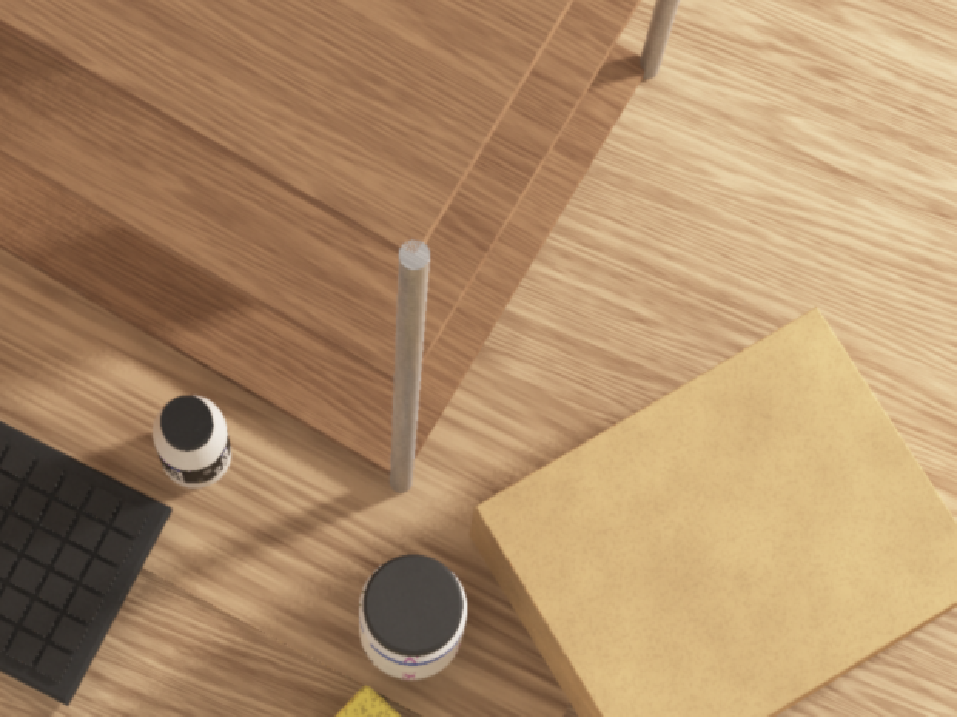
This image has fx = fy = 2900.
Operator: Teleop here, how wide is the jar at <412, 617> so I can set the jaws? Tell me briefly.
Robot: I'd say 0.06 meters.
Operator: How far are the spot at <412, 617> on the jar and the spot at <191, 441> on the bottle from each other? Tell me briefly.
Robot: That's roughly 0.16 meters.
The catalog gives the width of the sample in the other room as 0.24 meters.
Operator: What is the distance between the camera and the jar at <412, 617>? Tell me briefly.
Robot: Its depth is about 1.6 meters.
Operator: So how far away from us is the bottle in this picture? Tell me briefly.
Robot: The camera is 1.64 meters from the bottle.
